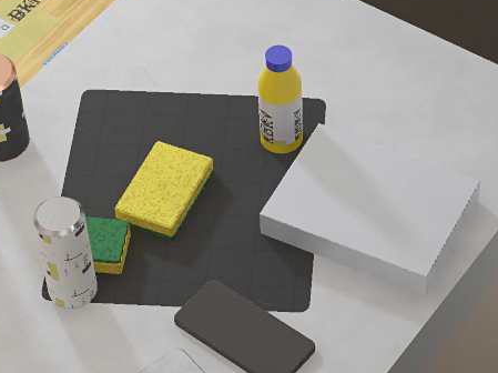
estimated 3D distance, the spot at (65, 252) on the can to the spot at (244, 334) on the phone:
0.21 meters
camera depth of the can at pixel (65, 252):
1.79 meters
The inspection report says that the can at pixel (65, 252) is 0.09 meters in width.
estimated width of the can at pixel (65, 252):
0.09 meters
